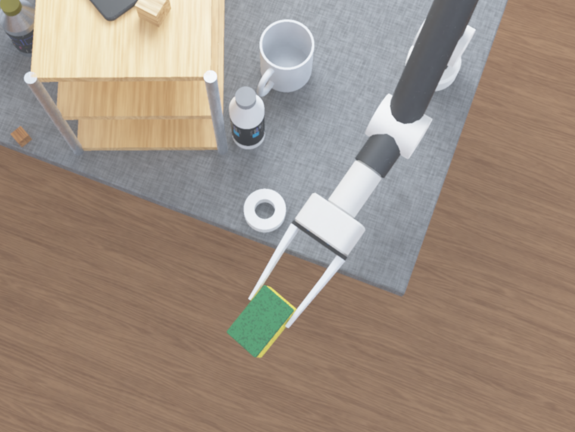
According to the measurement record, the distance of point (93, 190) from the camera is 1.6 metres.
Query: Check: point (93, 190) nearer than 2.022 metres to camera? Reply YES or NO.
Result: YES
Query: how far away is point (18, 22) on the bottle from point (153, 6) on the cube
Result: Straight line: 0.247 metres.
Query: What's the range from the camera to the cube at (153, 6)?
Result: The camera is 0.812 metres from the cube at (153, 6).
